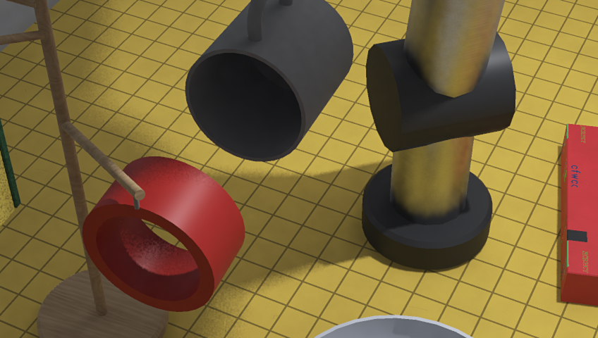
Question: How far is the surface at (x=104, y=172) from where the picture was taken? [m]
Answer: Approximately 1.062 m

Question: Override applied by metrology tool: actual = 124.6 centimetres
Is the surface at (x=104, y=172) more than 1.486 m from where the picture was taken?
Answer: No

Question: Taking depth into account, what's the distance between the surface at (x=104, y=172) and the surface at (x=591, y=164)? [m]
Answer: Approximately 0.537 m

